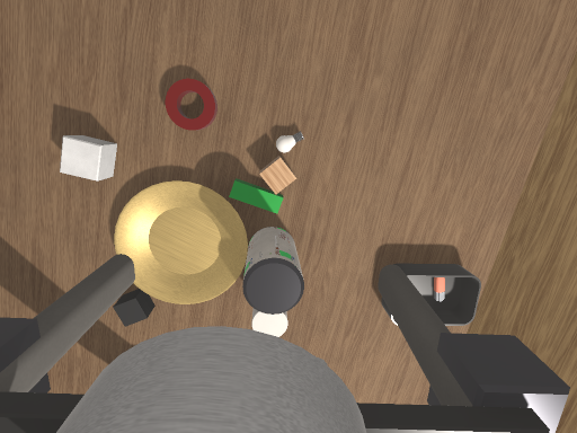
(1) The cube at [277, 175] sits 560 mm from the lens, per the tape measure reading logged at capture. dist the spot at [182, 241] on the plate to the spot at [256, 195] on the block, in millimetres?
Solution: 173 mm
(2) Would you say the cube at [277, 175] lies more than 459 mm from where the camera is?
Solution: Yes.
